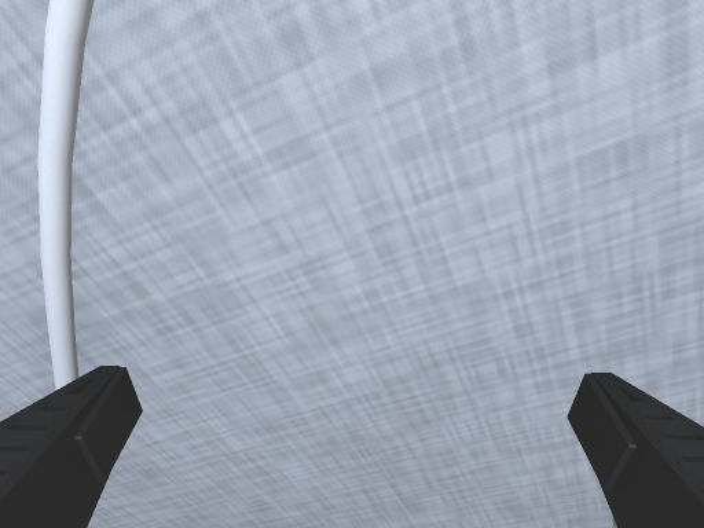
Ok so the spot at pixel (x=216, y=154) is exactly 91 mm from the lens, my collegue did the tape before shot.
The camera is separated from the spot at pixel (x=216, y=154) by 91 mm.
